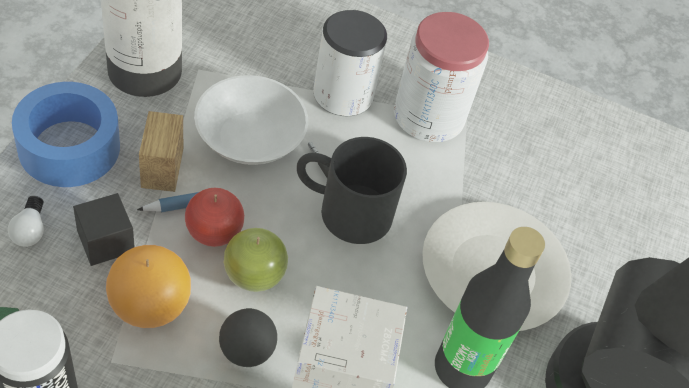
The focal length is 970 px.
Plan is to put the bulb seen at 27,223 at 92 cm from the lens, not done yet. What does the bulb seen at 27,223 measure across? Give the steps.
Depth ≈ 98.1 cm
Endpoints: (10, 221), (41, 221)
Apparent size = 41 − 10 = 31 px
Physical size = depth × apparent size ÷ focal length = 98.1 × 31 ÷ 970 = 3.1 cm
